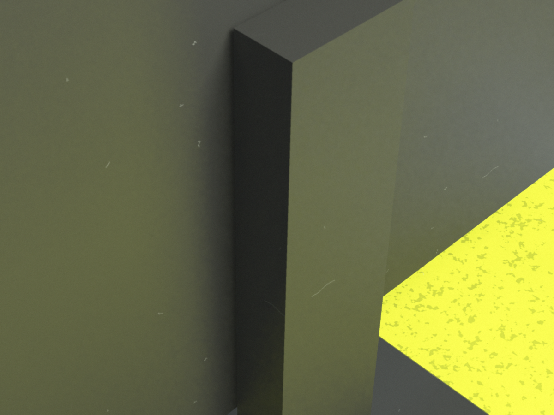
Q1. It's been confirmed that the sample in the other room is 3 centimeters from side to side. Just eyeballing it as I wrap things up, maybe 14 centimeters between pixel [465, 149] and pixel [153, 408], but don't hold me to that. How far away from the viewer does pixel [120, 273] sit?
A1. Roughly 38.7 centimeters.

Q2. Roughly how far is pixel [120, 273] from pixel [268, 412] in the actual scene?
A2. Roughly 10.9 centimeters.

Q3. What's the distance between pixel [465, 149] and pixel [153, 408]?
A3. Roughly 17.8 centimeters.

